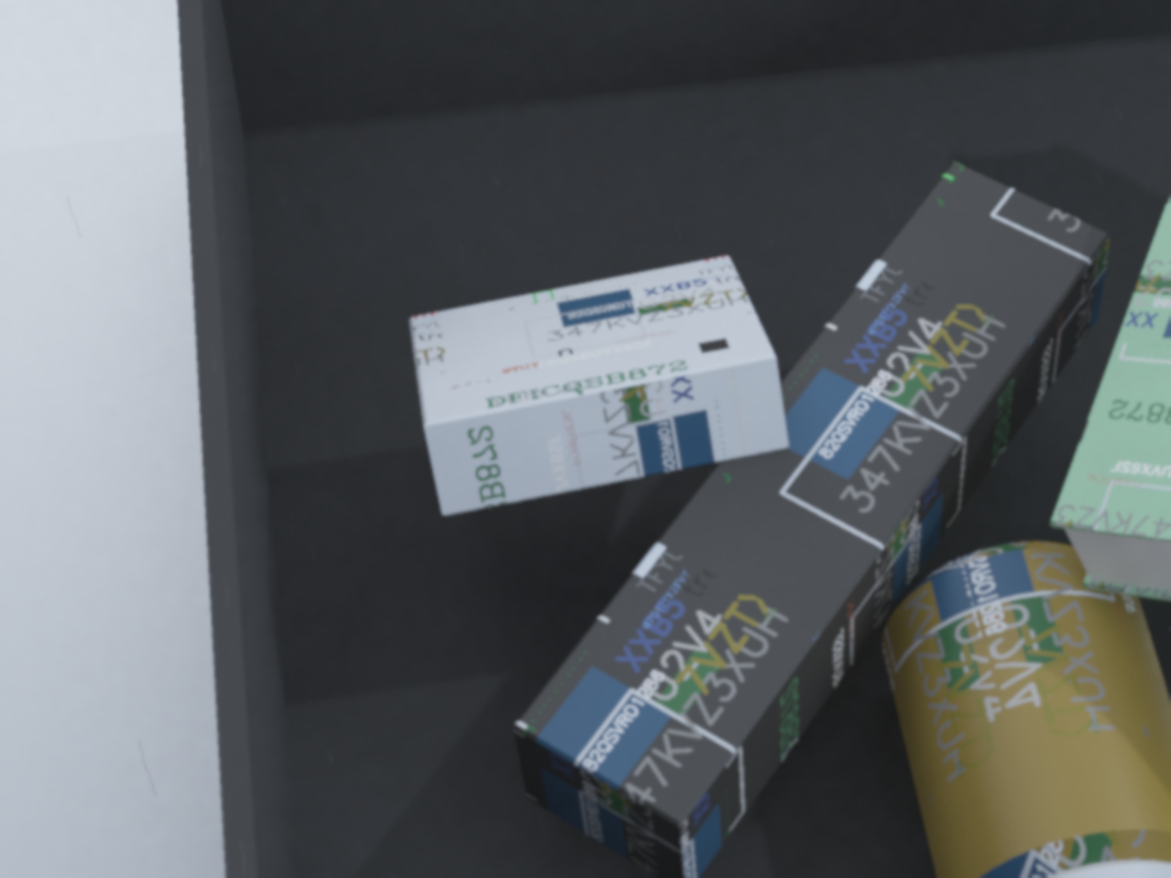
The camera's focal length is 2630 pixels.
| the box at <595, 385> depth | 62 cm |
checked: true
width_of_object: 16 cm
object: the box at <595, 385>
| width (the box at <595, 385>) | 16 cm |
